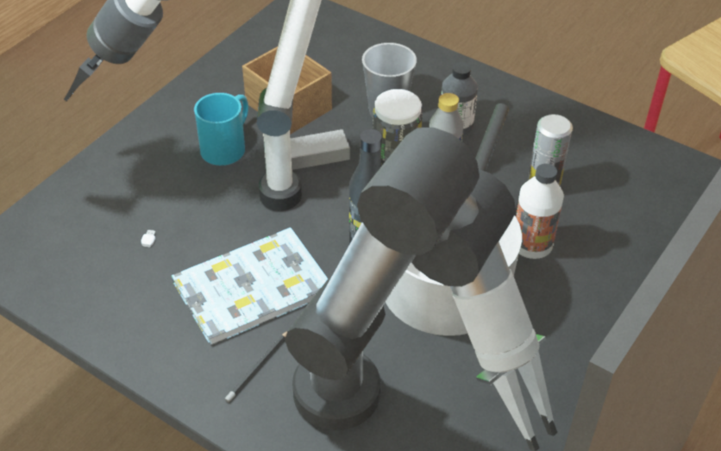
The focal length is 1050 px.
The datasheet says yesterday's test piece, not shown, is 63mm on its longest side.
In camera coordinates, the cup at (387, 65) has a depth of 1830mm.
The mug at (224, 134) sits 1712mm from the camera.
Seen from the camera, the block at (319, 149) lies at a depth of 1744mm.
